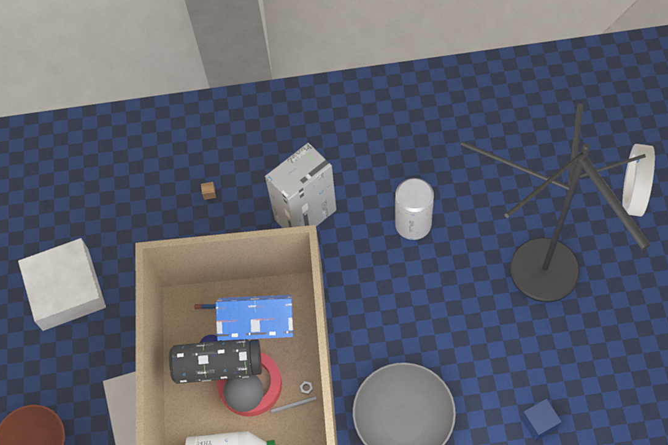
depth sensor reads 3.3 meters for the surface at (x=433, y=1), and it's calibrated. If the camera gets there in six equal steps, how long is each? 0.55 meters.
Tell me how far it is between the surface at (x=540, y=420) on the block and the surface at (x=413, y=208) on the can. ~0.41 meters.
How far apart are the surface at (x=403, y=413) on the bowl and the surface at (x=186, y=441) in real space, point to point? ~0.37 meters.
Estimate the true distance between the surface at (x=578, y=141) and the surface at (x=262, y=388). ~0.65 meters.
